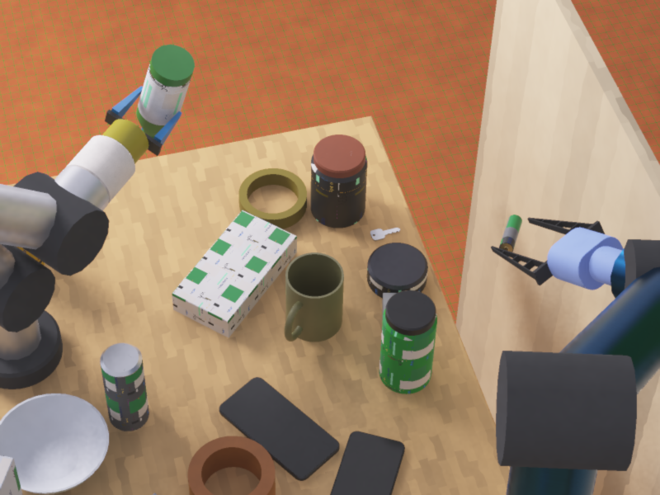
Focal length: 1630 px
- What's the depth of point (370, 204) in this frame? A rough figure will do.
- Maybe 2.4 m.
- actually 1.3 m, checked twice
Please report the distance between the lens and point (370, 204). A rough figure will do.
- From what you told me, 1.3 m.
